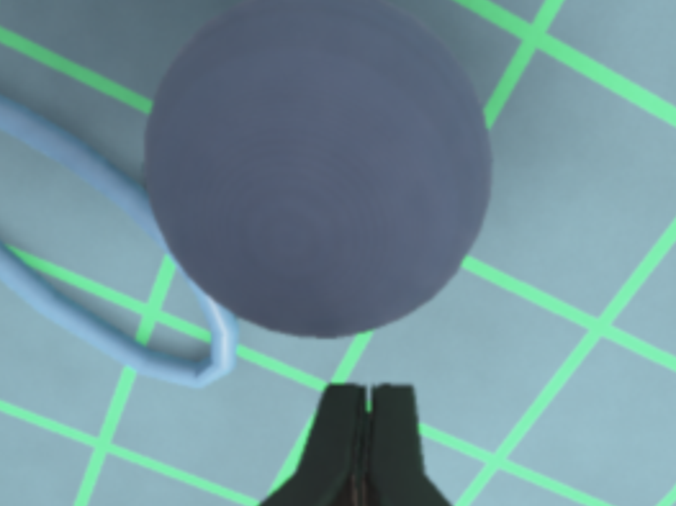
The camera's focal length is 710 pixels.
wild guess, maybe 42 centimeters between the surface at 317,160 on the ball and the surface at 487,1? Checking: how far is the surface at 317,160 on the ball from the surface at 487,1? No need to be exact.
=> roughly 6 centimeters
